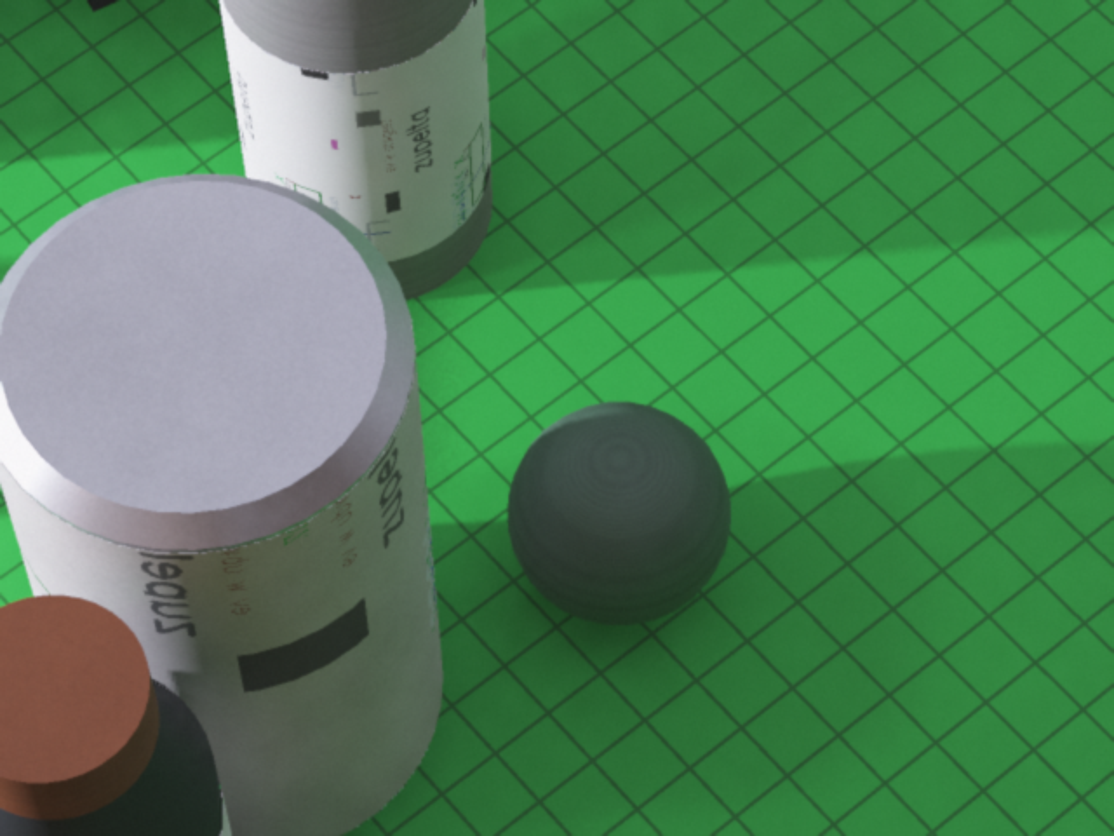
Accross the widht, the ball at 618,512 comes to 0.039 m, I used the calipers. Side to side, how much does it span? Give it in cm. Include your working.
Real span = 3.9 cm (as stated)
So the width is 3.9 cm.
